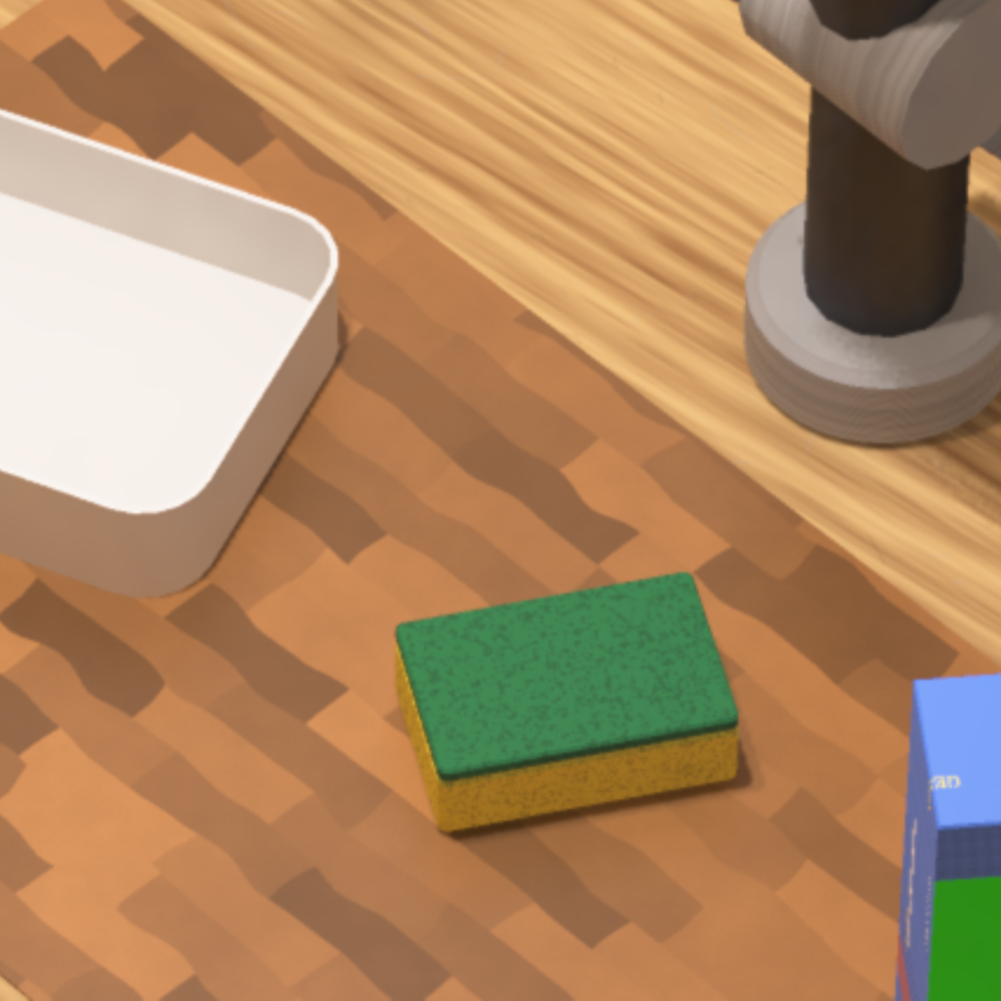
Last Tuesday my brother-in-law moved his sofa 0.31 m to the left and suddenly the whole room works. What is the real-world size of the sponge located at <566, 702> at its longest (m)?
Approx. 0.1 m
